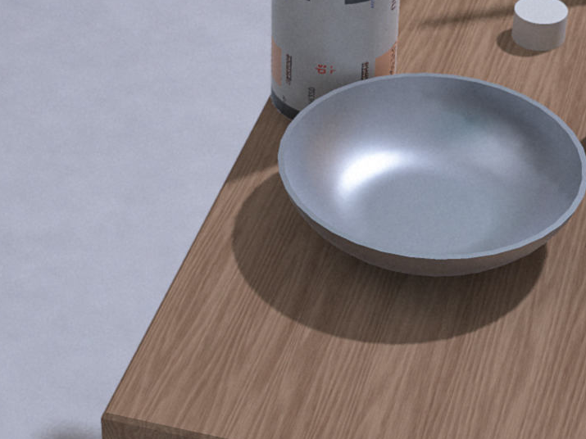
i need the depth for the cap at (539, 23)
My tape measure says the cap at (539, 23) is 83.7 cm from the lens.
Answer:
83.7 cm.
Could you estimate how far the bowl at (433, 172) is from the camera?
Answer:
That's 76.9 cm.
